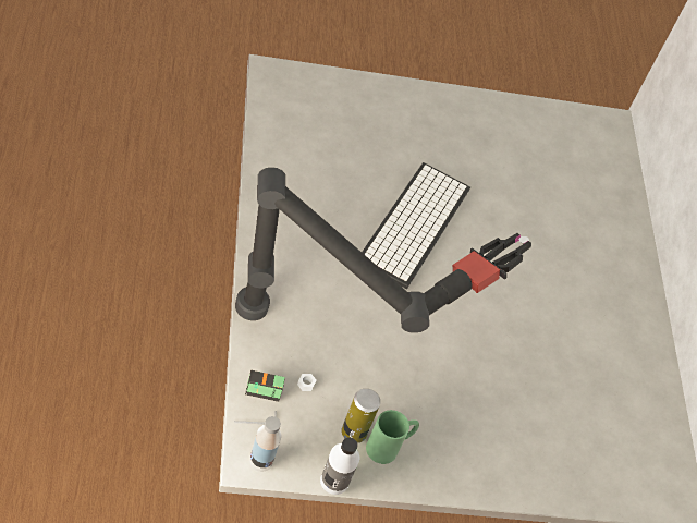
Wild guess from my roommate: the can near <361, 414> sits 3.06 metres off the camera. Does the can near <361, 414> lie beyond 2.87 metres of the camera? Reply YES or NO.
NO
